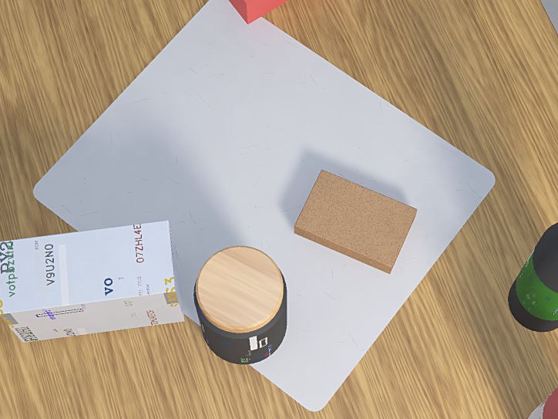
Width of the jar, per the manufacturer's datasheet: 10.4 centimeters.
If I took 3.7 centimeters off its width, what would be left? 6.7 centimeters.
